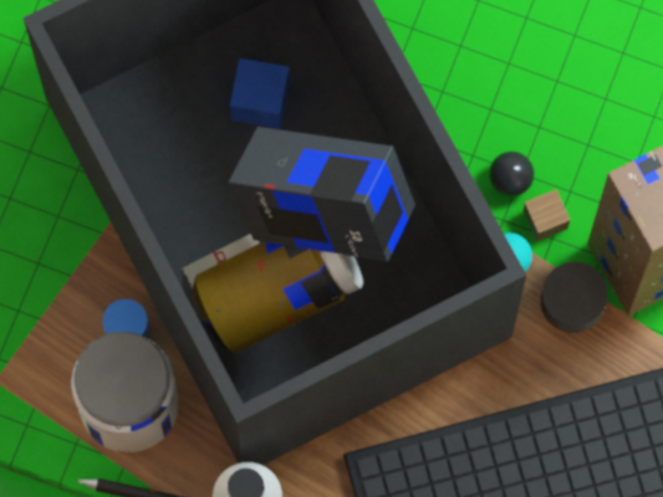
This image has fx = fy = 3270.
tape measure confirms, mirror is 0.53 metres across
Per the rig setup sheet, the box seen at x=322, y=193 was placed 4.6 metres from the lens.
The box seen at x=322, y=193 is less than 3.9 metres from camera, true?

No

